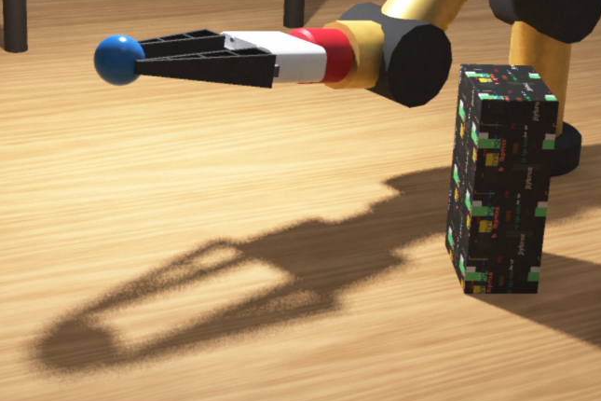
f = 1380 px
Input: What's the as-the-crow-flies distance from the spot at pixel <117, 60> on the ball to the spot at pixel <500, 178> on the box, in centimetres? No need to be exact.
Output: 31 centimeters
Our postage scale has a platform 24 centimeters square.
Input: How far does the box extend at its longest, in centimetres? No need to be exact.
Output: About 19 centimeters, I think.
